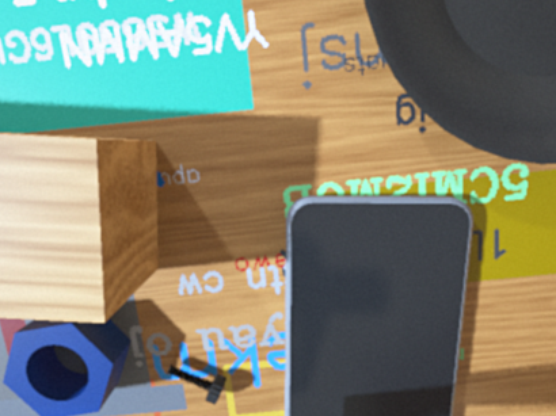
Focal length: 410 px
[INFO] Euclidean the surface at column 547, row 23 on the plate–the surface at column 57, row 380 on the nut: 23.5 cm
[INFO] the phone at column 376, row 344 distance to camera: 16.8 cm
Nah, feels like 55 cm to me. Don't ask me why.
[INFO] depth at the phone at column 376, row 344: 16.8 cm
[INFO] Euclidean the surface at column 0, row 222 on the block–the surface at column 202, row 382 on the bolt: 10.1 cm
